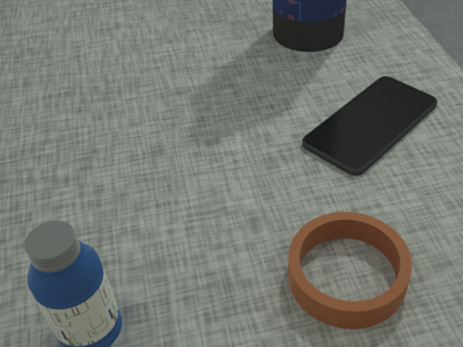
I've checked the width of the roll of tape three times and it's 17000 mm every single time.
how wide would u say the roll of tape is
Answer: 17000 mm can't be right. It looks like about 90 mm.
